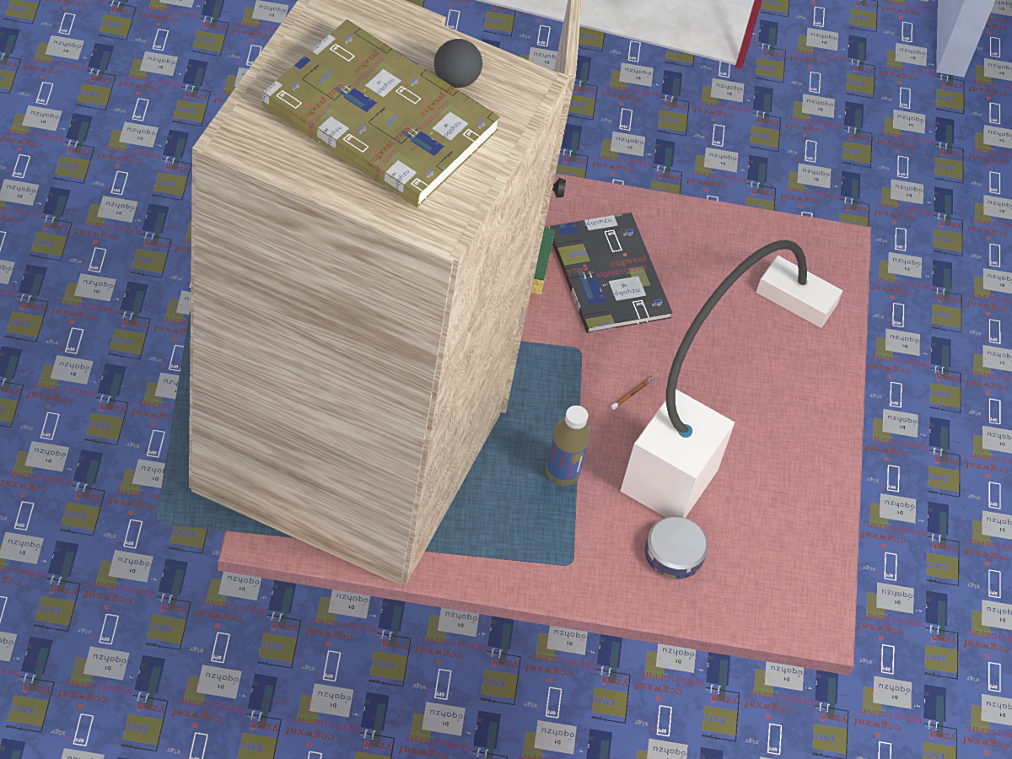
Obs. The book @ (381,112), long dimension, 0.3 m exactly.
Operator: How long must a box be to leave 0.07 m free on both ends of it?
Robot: 0.44 m
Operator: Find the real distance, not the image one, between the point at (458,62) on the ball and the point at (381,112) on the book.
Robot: 0.14 m
